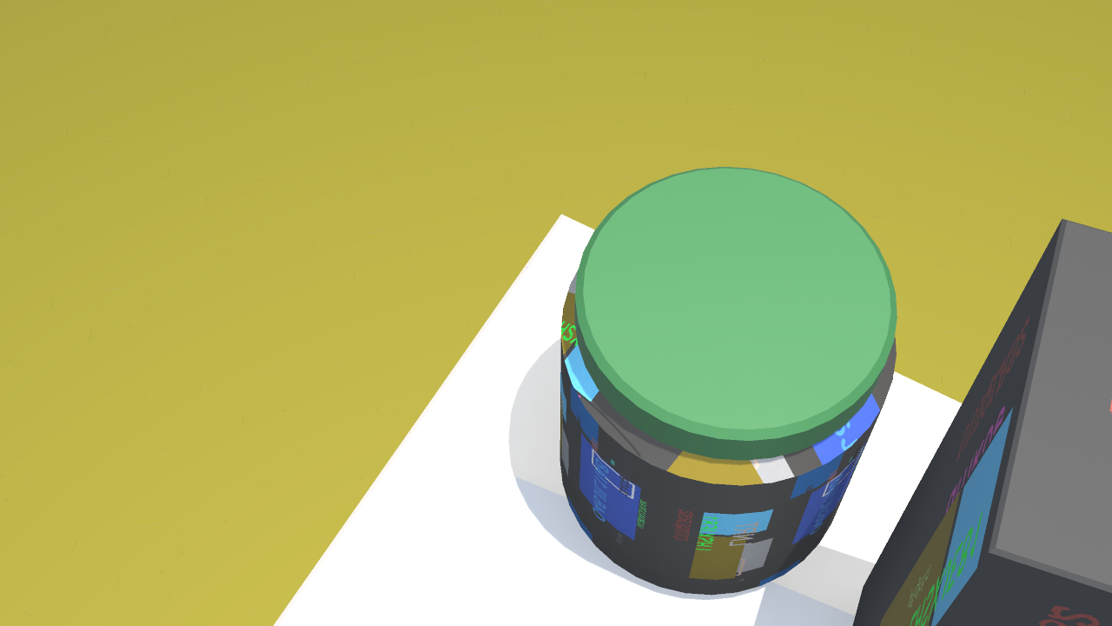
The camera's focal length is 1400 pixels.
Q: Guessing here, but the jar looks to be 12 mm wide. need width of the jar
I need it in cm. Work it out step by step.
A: Depth ≈ 36.3 cm
Edges: (560, 377), (890, 384)
Apparent span = √((890 - 560)² + (384 - 377)²) = 330 px
True span = depth × apparent span / focal length = 36.3 × 330 / 1400 = 8.6 cm
